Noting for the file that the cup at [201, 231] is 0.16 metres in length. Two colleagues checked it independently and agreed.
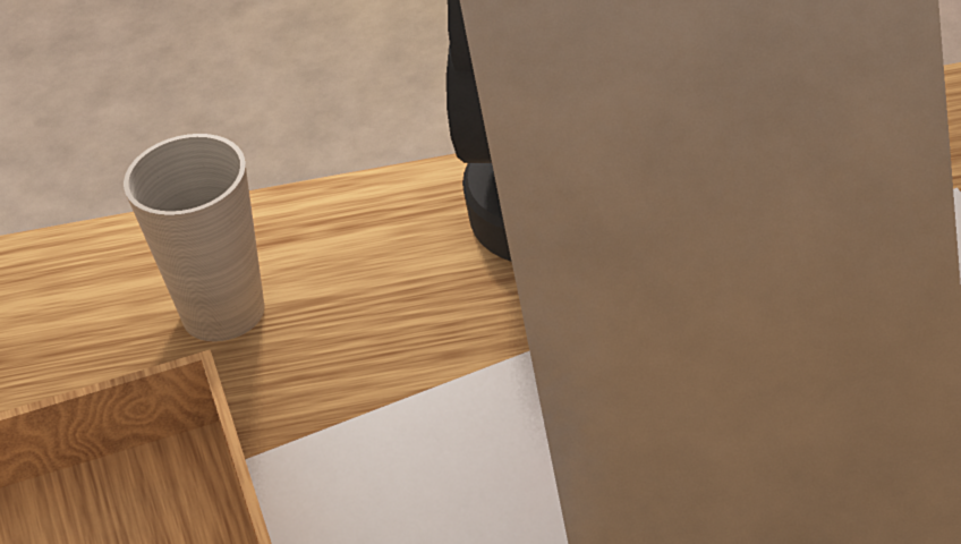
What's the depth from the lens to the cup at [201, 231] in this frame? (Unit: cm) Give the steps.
True size ≈ 16.0 cm (as stated)
Opposite edges: (169, 139), (252, 328)
Apparent size = √((252 - 169)² + (328 - 139)²) = 206 px
Focal length ≈ 3270 px
Distance = focal length · true size / apparent size = 3270 · 16.0 / 206 = 254.0 cm
